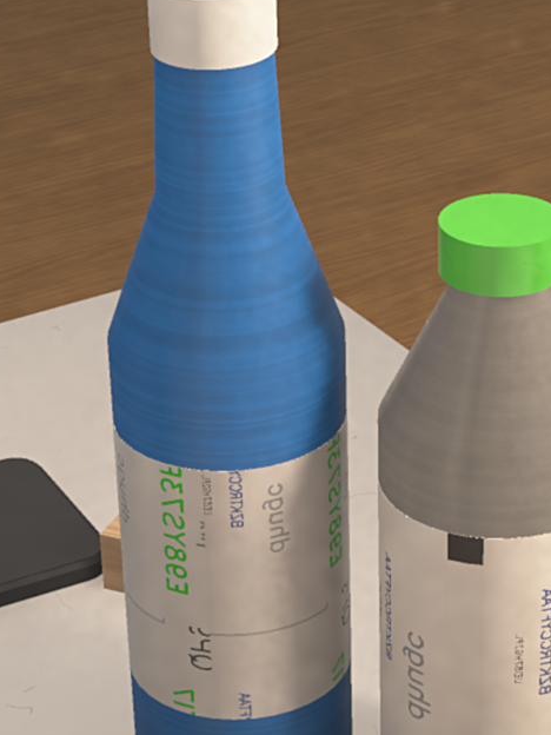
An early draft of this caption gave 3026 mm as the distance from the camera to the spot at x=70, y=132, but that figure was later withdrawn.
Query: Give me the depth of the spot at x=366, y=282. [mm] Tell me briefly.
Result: Around 2852 mm.
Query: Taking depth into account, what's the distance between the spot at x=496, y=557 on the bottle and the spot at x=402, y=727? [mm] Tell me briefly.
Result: Approximately 65 mm.
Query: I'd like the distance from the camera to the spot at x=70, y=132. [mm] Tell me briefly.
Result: Close to 3265 mm.
